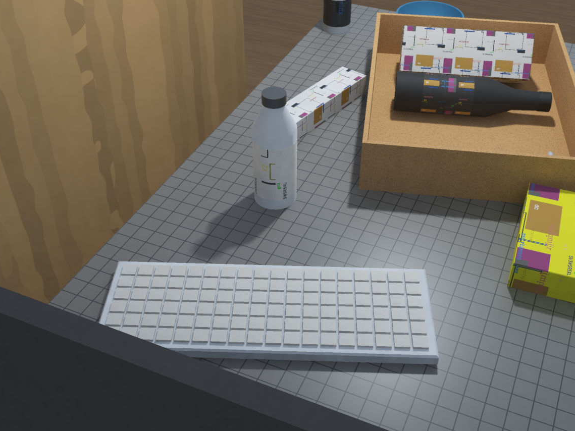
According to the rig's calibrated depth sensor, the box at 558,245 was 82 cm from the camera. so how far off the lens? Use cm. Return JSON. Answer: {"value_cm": 82}
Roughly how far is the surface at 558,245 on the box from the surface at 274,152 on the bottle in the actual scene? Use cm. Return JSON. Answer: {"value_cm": 34.9}
